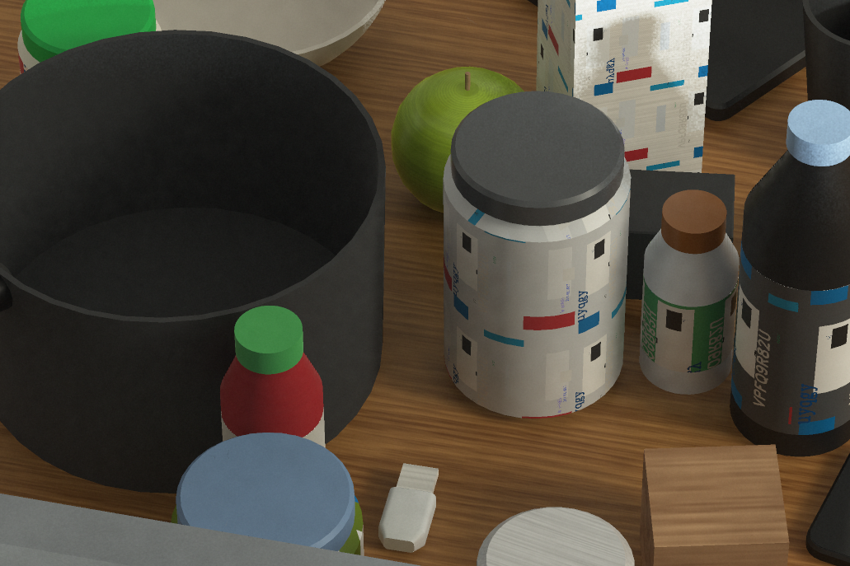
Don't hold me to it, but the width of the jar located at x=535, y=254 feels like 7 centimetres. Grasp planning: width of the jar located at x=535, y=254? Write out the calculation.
Depth ≈ 177.3 cm
Opposite edges: (443, 254), (626, 254)
Size in the image = 626 - 443 = 183 px
Focal length ≈ 3840 px
True size = depth * size in the image / focal length = 177.3 * 183 / 3840 = 8.4 cm
